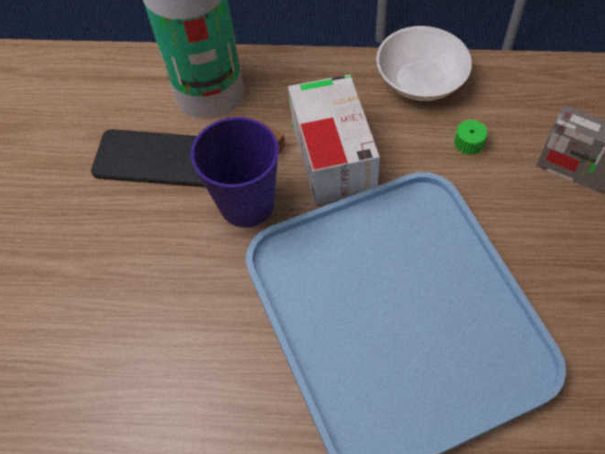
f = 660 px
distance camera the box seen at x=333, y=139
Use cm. 73.2cm
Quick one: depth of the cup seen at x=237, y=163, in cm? 76.2cm
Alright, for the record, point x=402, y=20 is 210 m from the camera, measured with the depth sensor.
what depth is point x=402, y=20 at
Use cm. About 209.8cm, going by the photo. Is 210 m a typo?
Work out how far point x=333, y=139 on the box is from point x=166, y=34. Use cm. 21cm
